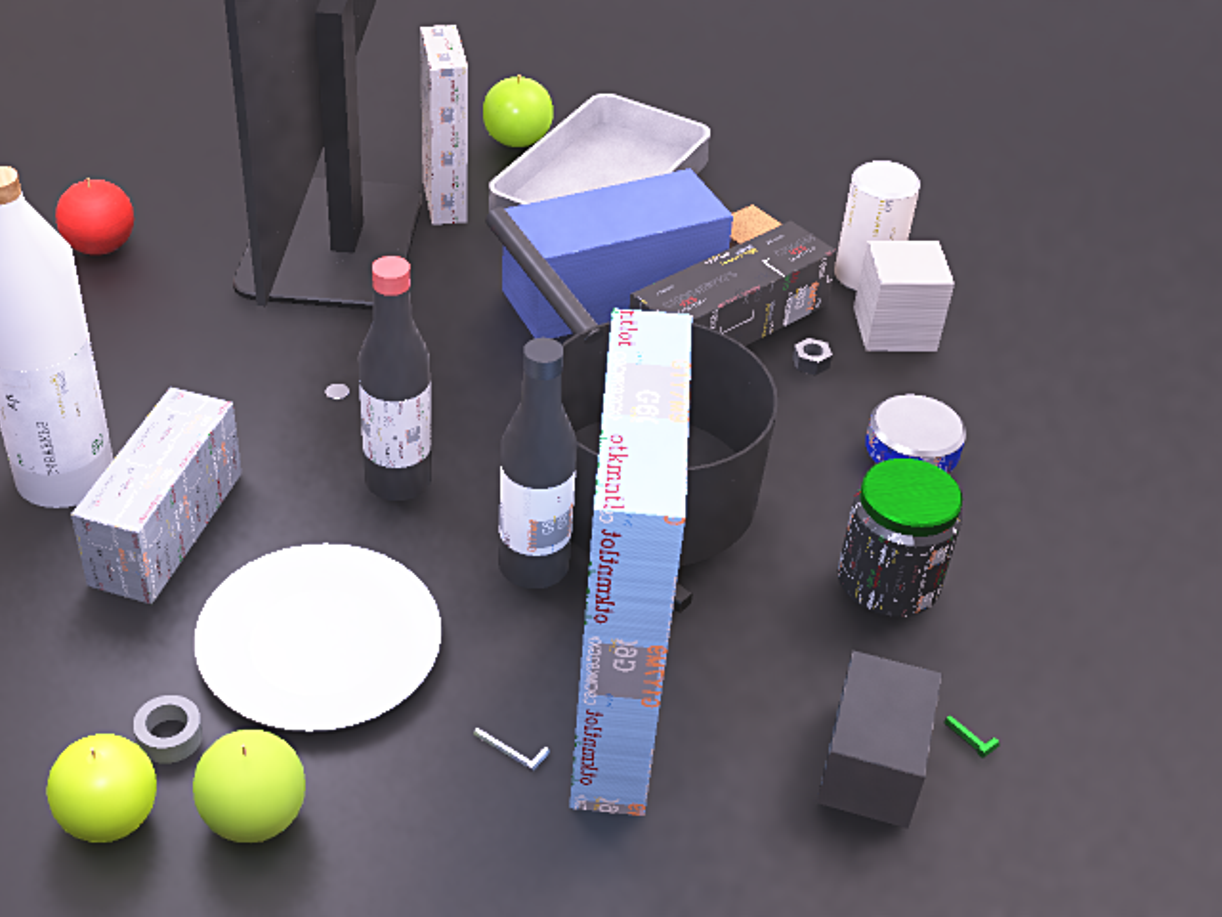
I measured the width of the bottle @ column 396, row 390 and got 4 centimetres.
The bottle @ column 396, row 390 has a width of 4 centimetres.
